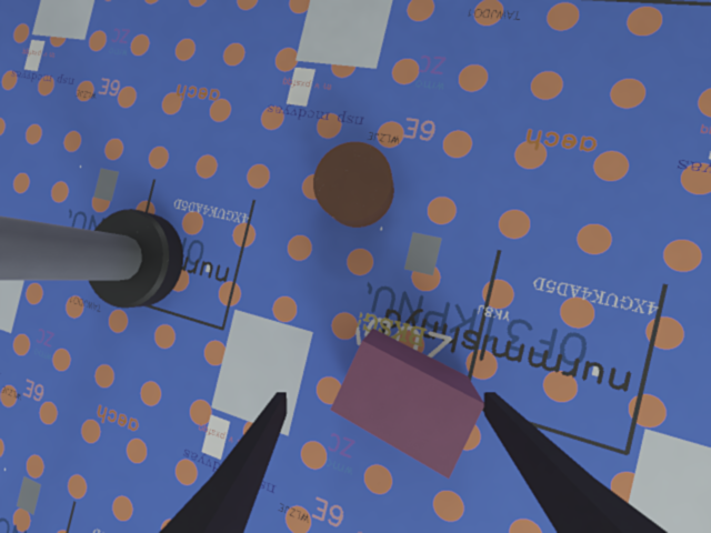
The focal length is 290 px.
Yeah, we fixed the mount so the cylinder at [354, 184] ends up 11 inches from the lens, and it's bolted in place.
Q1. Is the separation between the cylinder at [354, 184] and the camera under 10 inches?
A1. No

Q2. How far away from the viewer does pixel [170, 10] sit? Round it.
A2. 15 inches

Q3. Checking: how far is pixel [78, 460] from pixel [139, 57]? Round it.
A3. 20 inches

